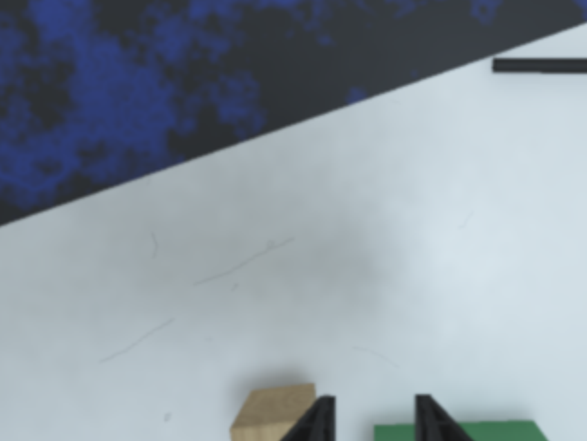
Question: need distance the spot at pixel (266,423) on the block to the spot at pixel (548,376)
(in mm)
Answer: About 128 mm.

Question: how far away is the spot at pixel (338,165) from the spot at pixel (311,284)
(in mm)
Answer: ~54 mm

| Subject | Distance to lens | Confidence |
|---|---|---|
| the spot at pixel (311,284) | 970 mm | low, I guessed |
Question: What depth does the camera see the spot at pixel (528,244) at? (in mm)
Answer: 247 mm.

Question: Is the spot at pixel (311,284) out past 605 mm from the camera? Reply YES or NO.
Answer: NO

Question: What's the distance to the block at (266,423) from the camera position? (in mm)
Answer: It's 223 mm away.

